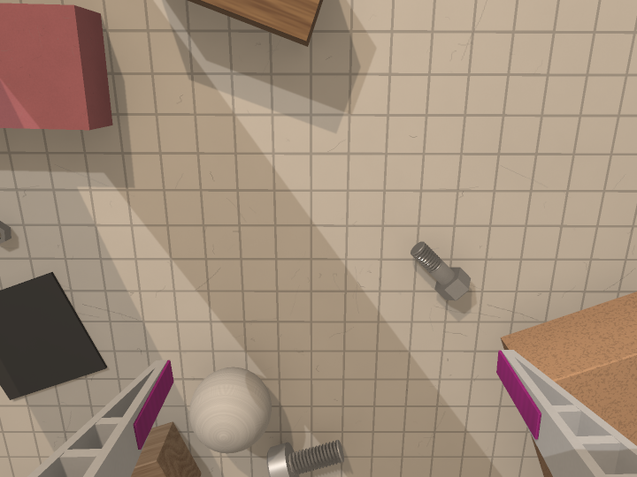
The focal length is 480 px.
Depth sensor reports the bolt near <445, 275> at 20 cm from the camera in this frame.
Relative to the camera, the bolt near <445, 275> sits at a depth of 20 cm.
